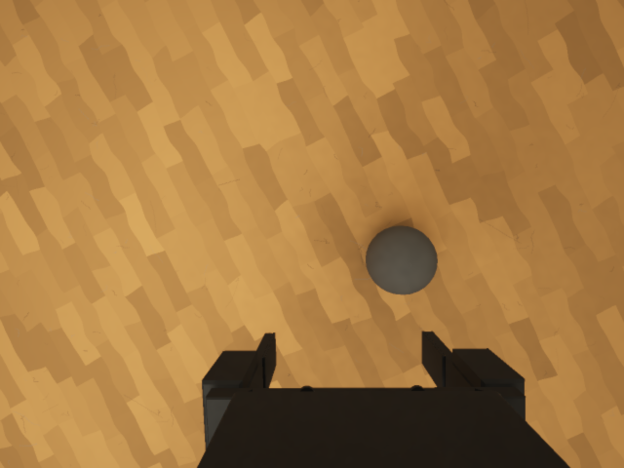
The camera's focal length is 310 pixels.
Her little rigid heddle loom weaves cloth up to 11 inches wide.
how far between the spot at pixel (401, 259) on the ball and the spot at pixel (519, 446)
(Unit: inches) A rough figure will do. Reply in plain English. The straight-line distance between the spot at pixel (401, 259) on the ball and the spot at pixel (519, 446) is 6 inches.
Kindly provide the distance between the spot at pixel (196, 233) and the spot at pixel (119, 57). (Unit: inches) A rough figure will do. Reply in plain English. From the spot at pixel (196, 233) to the spot at pixel (119, 57) it is 7 inches.
